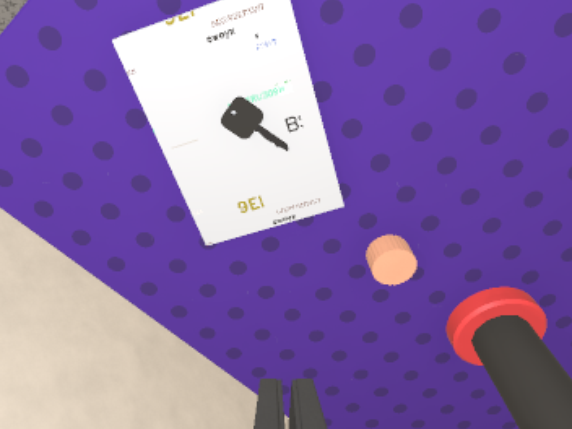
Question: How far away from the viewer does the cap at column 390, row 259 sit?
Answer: 39.7 centimeters

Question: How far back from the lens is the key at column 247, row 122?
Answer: 33.3 centimeters

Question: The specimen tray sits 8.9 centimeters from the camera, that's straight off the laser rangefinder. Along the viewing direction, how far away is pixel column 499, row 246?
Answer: 42.8 centimeters

